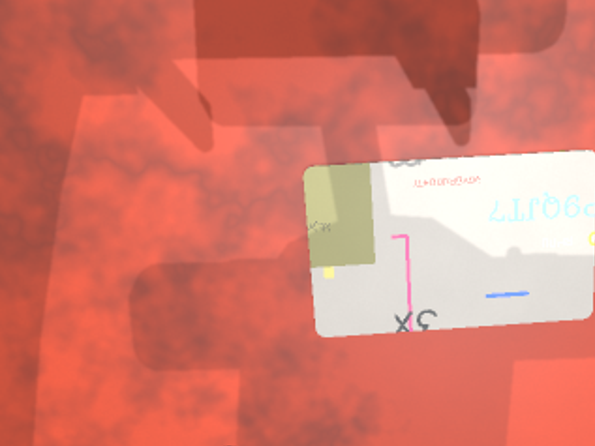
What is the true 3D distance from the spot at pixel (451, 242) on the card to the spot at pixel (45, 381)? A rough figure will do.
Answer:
approx. 13 cm
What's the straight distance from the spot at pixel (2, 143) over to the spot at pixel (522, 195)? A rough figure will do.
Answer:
approx. 15 cm
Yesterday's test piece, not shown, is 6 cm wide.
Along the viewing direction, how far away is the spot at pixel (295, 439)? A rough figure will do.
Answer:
approx. 22 cm
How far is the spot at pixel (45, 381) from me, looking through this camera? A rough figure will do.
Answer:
approx. 22 cm
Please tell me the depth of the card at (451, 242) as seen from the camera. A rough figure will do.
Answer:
approx. 19 cm
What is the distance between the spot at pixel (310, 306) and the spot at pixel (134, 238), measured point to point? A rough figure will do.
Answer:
approx. 6 cm
